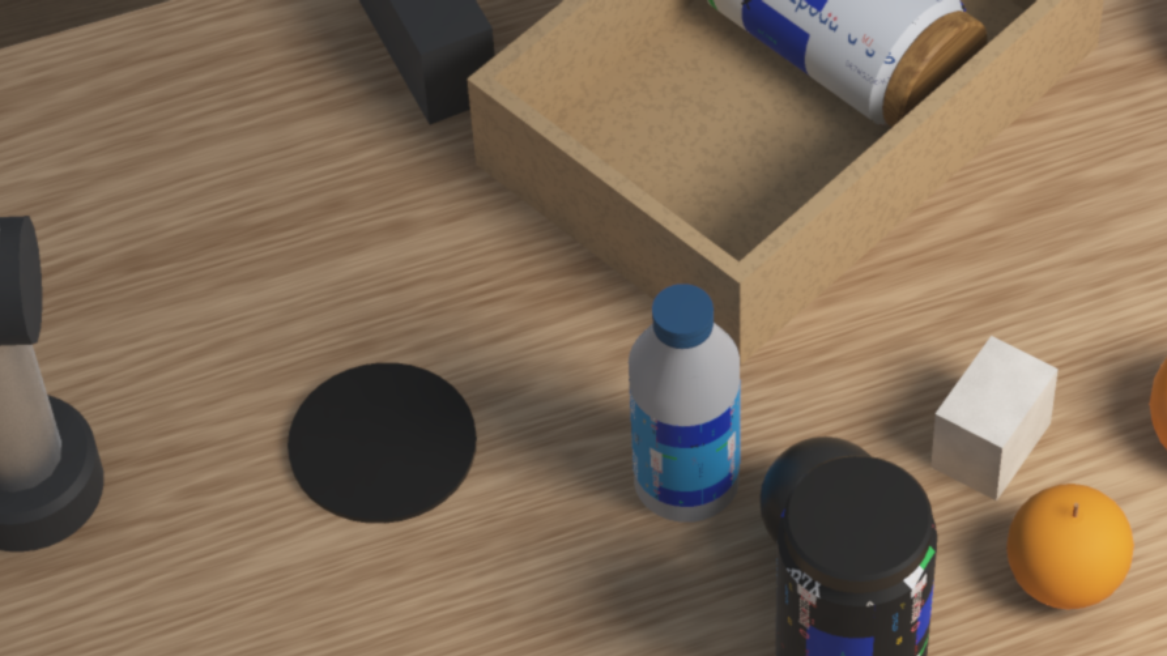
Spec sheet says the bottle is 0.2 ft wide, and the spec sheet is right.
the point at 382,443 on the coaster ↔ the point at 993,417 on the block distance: 1.2 ft.
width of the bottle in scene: 0.2 ft.
